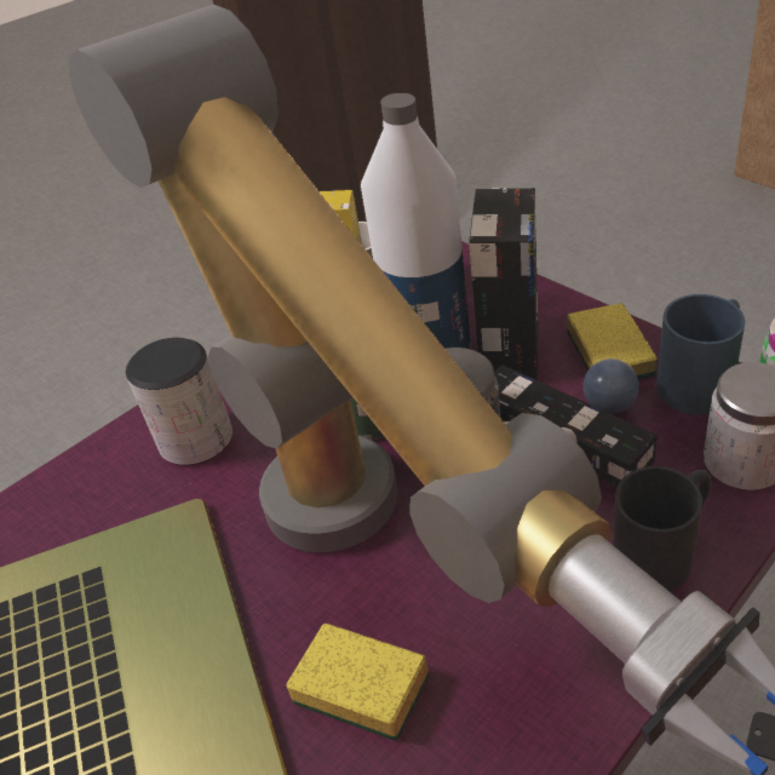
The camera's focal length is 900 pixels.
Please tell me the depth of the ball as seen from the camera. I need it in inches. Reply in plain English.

35 inches, roughly.

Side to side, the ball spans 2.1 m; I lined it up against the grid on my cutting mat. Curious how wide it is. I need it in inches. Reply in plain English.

Roughly 2.1 inches. The 2.1 m figure must have the wrong number or unit.

